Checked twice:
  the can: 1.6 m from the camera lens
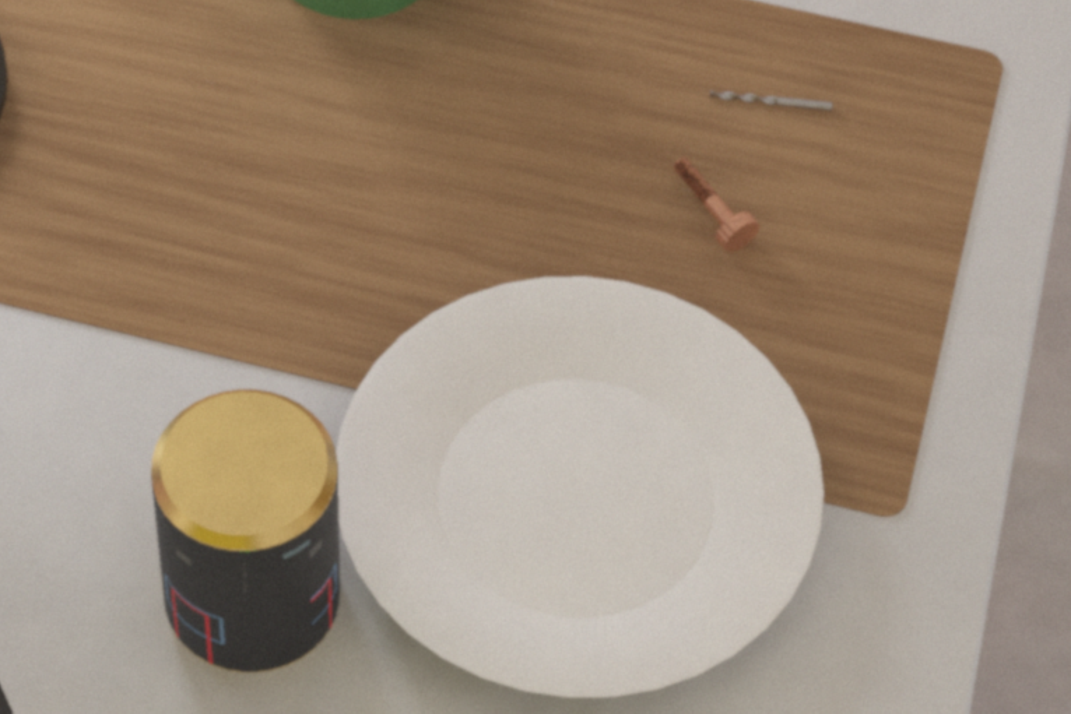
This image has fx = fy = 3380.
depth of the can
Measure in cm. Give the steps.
Depth ~ 160.0 cm (as stated)
So the depth is 160.0 cm.
